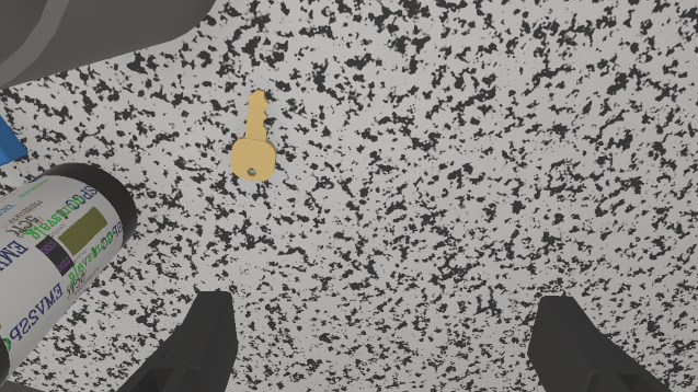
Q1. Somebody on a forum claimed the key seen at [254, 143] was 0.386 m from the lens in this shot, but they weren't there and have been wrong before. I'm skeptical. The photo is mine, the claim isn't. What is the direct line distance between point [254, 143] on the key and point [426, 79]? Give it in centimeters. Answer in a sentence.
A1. My estimate is 7.7 centimetres.

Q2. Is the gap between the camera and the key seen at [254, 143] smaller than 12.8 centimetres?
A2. No.

